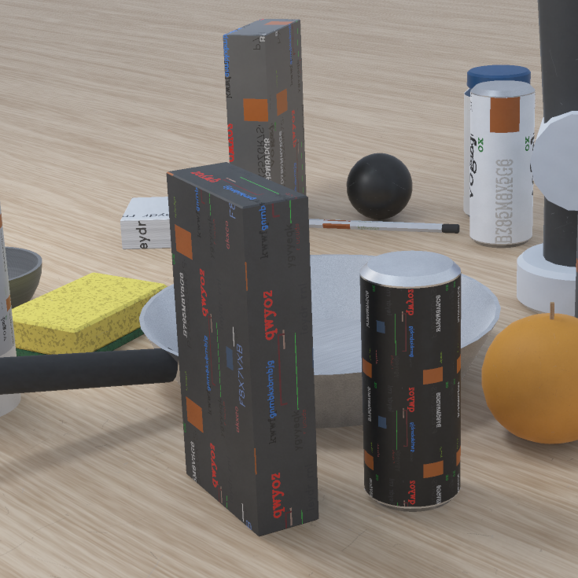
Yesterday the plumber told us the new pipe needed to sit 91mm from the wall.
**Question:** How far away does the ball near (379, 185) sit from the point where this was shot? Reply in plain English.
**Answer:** Roughly 1299mm.

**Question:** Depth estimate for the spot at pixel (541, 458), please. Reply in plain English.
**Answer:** 846mm or so.

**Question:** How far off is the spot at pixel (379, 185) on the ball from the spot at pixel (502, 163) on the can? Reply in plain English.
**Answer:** About 131mm.

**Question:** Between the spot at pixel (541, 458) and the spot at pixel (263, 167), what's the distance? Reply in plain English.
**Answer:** approx 516mm

